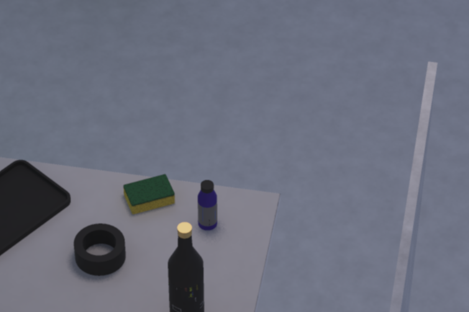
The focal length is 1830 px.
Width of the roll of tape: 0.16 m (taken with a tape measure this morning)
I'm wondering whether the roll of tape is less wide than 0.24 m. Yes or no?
Yes.
